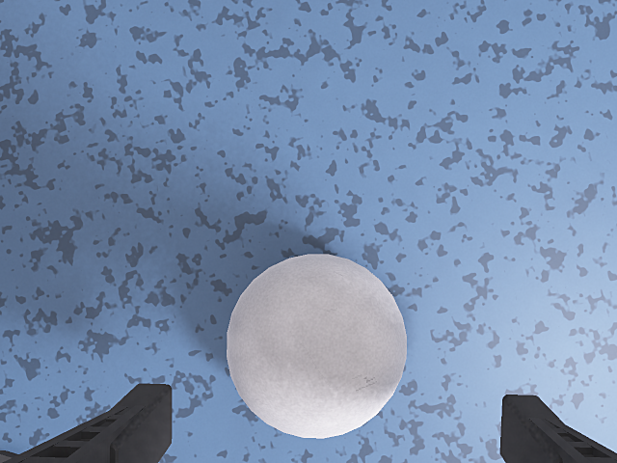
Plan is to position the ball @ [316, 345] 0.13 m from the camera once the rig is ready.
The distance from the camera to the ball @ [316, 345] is 0.15 m.
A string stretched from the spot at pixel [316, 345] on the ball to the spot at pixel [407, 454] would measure 0.08 m.
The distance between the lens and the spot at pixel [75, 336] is 0.21 m.
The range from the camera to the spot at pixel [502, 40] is 0.2 m.
